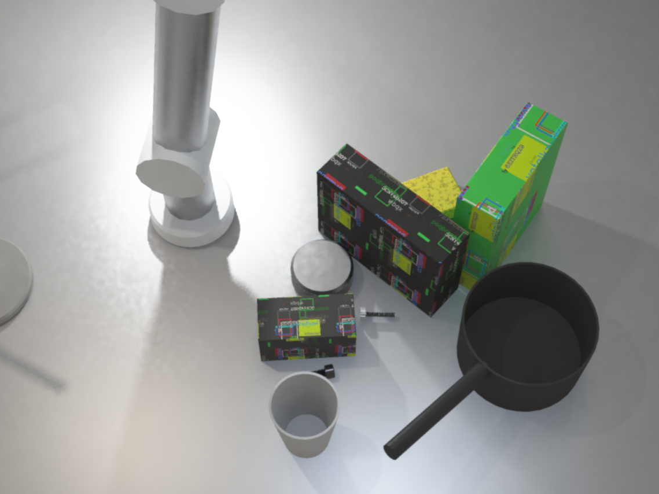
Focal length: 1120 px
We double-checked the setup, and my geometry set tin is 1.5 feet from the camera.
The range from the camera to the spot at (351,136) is 5.4 feet.
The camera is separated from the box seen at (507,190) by 4.5 feet.
